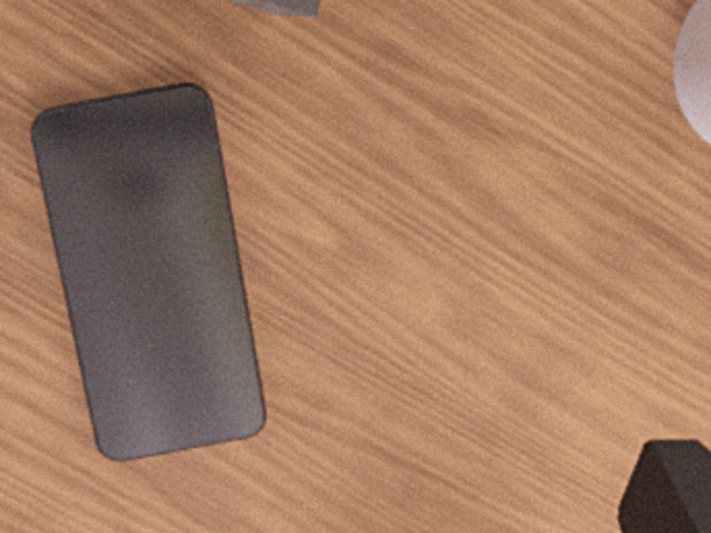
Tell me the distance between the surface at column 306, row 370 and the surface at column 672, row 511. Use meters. Around 0.34m
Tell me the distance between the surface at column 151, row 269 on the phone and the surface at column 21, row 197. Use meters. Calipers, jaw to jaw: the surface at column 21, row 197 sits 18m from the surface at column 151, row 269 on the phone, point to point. I think there's been a mix-up: it looks like 0.06m, not 18m.
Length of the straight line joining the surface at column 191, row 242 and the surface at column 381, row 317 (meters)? Around 0.088m
